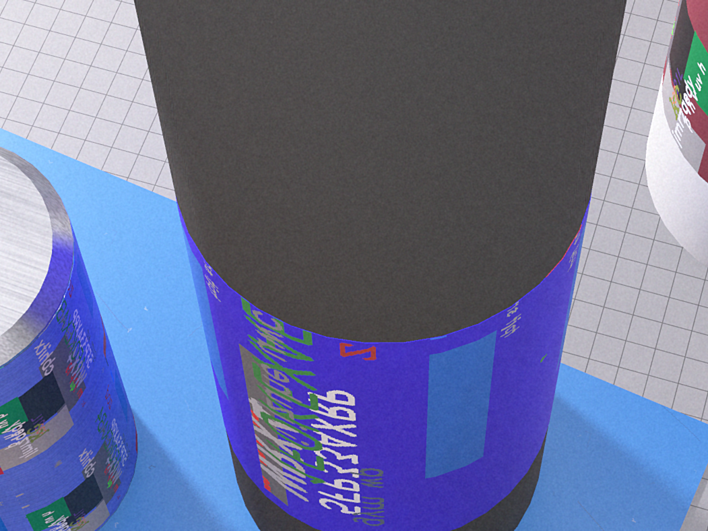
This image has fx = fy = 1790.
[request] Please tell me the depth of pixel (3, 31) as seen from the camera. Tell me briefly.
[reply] The depth is 583 mm.
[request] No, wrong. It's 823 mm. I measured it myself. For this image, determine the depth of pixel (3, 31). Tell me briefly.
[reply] I'll go with the given 823 mm.
